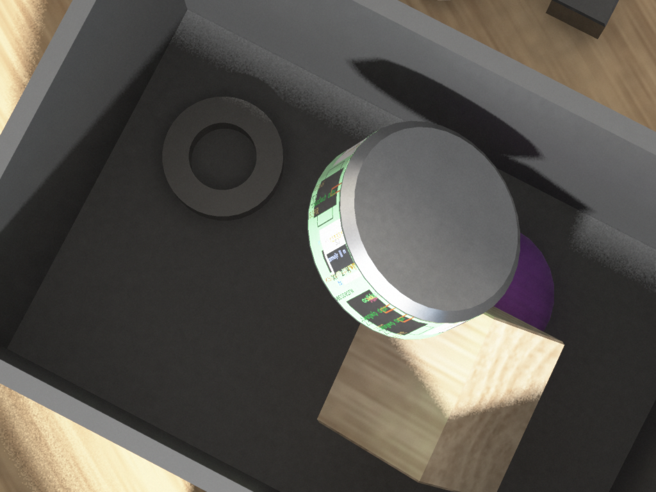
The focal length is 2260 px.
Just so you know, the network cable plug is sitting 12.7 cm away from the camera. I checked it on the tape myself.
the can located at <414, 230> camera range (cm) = 89.9
